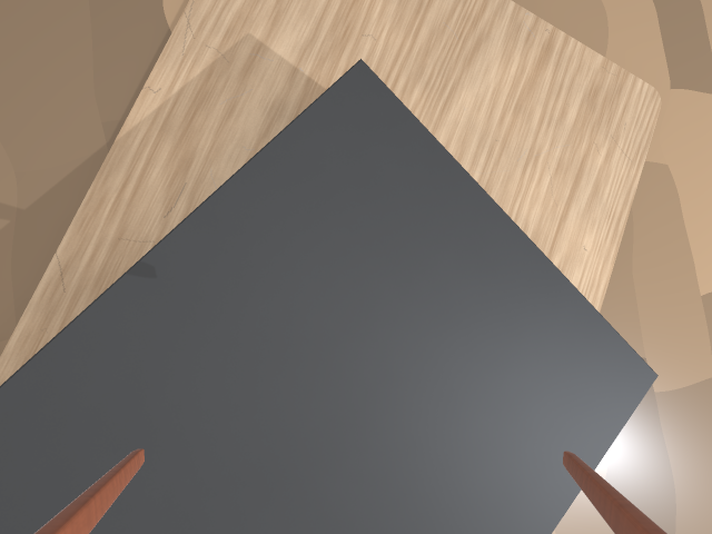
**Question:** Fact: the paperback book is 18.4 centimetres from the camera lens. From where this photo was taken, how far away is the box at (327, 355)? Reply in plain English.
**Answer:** Looks like 17.3 centimetres.

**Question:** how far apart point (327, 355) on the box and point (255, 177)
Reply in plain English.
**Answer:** Roughly 8.1 centimetres.

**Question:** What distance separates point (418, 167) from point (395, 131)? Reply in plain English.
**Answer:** Approximately 2 centimetres.

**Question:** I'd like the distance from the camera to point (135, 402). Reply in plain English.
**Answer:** Looks like 15.6 centimetres.

